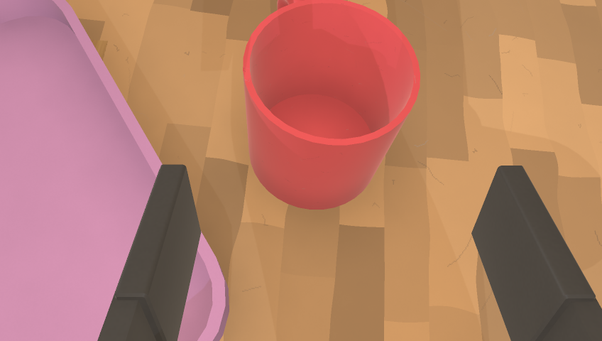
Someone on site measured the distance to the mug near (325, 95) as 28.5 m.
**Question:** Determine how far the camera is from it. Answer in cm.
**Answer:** 28.5 m can't be right. It looks like about 28.5 cm.

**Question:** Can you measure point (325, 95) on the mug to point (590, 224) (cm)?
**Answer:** ~18 cm

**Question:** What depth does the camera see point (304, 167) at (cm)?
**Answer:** ~20.6 cm

